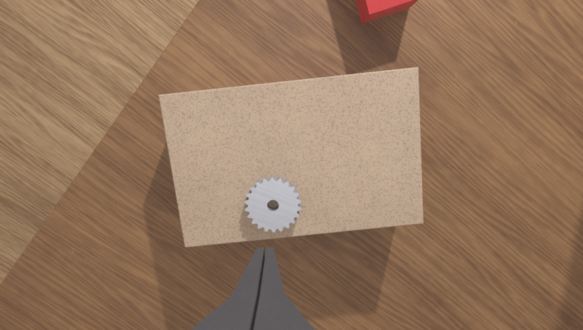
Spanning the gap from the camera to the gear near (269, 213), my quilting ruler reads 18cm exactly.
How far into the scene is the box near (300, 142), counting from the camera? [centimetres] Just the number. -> 18
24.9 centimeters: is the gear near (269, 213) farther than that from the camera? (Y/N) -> N
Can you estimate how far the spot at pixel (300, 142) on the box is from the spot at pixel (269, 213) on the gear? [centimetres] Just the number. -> 4.5
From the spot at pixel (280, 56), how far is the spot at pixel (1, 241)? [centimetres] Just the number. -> 95
